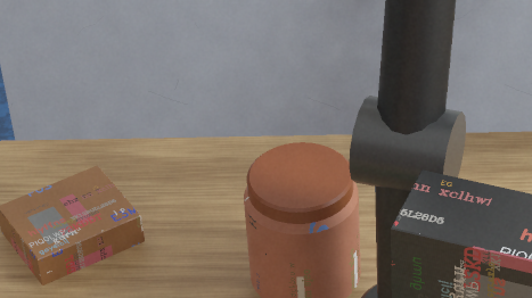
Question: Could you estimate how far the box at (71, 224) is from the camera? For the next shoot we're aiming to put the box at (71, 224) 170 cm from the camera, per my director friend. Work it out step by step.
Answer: True size ≈ 9.4 cm
Opposite edges: (14, 248), (127, 200)
Size in pixels = √((127 − 14)² + (248 − 200)²) = 123 px
Focal length ≈ 1840 px
Distance = focal length × true size ÷ size in pixels = 1840 × 9.4 ÷ 123 = 140.6 cm
